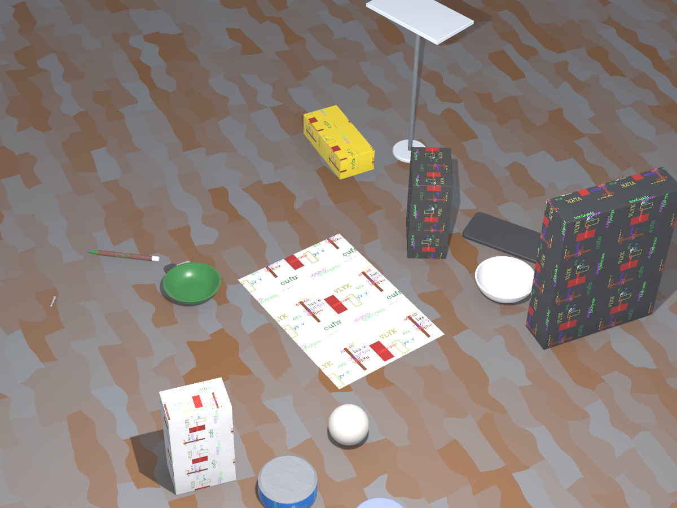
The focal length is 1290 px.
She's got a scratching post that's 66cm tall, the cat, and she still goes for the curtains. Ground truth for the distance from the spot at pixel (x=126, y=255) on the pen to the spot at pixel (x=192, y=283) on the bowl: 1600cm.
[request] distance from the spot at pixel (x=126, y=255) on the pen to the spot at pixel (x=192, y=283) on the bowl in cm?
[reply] Roughly 13cm. The 1600cm figure must have the wrong number or unit.
